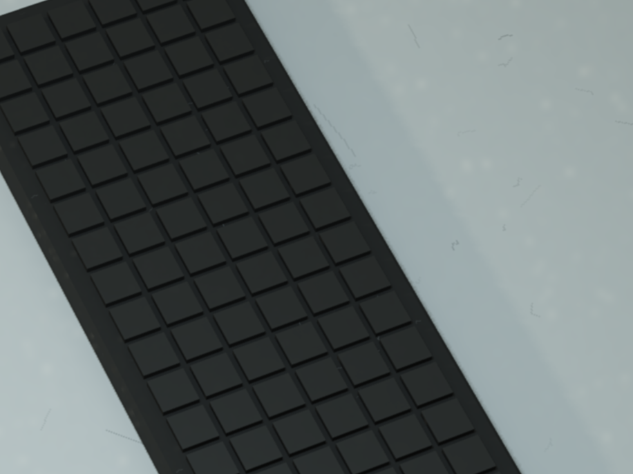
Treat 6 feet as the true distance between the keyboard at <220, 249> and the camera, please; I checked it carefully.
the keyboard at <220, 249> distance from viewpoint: 6 feet.
